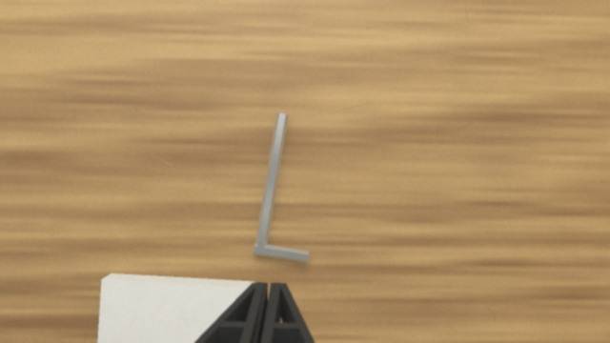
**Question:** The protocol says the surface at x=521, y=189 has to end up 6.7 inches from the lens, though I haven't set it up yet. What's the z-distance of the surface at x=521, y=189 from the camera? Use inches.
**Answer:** 7.2

